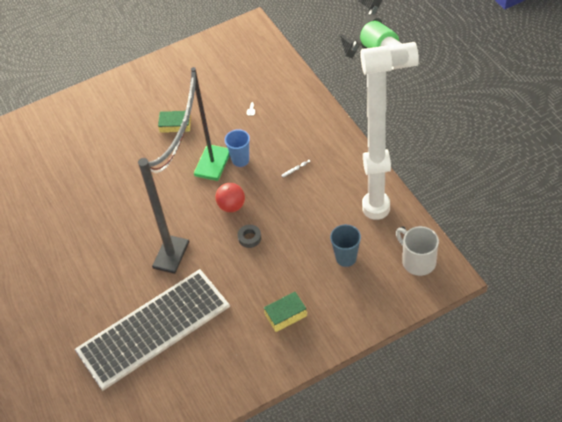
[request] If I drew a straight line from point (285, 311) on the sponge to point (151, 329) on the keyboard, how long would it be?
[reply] 32 cm.
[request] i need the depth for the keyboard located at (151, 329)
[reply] 222 cm.
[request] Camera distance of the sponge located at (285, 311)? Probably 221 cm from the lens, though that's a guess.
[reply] 220 cm.
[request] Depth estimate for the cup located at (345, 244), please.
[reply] 232 cm.
